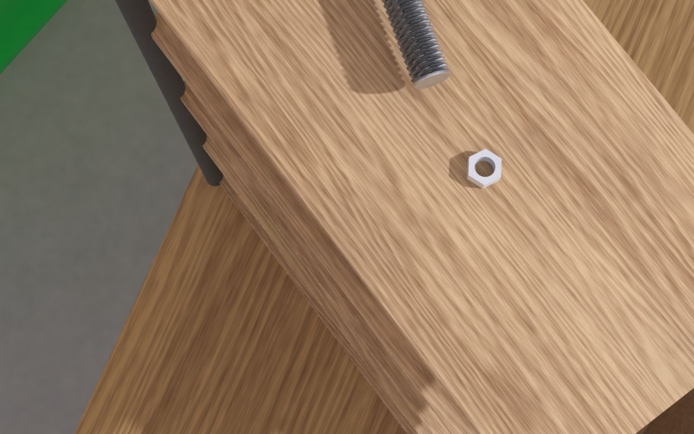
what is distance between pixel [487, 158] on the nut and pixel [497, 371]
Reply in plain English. Just about 10.5 centimeters.
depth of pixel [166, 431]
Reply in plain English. 119.3 centimeters, roughly.
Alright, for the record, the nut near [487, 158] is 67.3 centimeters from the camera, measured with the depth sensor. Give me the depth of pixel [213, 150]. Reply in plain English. It's 114.1 centimeters away.
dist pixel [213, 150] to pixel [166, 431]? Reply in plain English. I get 29.3 centimeters.
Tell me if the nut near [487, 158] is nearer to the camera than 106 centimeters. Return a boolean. True
